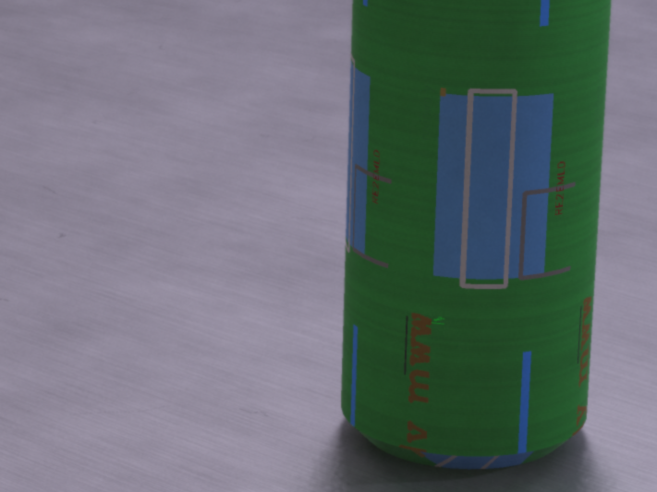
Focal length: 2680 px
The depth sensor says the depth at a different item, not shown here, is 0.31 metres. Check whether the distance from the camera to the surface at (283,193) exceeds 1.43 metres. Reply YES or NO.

NO

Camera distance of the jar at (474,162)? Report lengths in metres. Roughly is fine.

0.64

